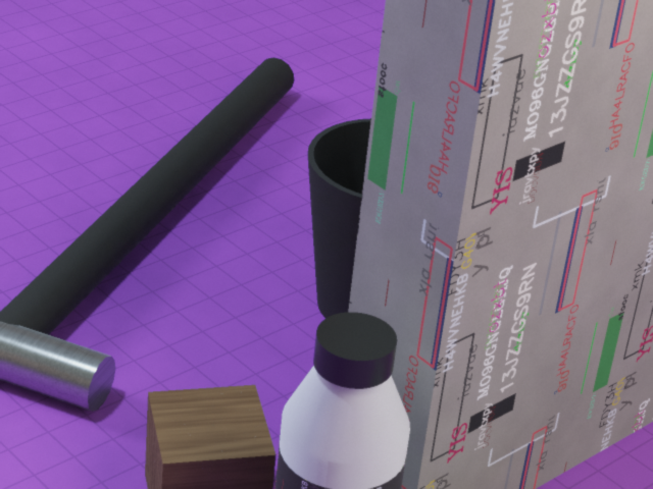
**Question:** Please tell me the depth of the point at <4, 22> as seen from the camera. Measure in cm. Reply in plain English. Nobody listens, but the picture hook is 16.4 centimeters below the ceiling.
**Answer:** The camera depth at the point at <4, 22> is 108.2 centimeters.

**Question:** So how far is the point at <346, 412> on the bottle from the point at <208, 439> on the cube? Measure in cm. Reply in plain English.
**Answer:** Straight-line distance, the point at <346, 412> on the bottle to the point at <208, 439> on the cube: 9.7 centimeters.

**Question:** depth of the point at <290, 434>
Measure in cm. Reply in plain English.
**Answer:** The z-distance from the camera to the point at <290, 434> is 60.8 centimeters.

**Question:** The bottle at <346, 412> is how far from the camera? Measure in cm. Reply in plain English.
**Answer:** The z-distance from the camera to the bottle at <346, 412> is 59.5 centimeters.

